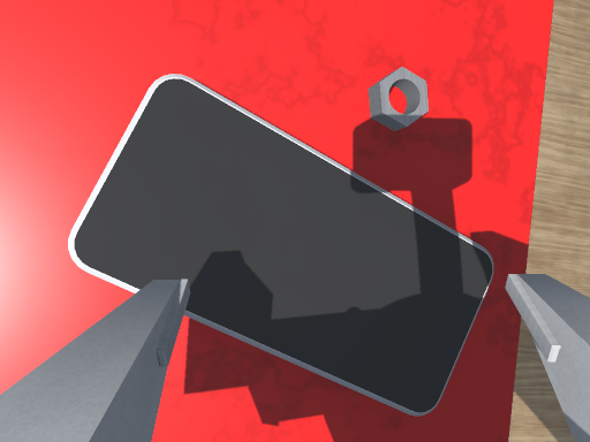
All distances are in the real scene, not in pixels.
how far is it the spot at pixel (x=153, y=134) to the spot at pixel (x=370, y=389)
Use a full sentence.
The spot at pixel (x=153, y=134) and the spot at pixel (x=370, y=389) are 0.118 m apart.
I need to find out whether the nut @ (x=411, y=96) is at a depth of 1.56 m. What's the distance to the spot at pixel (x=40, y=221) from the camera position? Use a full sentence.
The camera is separated from the spot at pixel (x=40, y=221) by 0.159 m.
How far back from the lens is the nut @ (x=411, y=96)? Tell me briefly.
The depth of the nut @ (x=411, y=96) is 0.191 m.
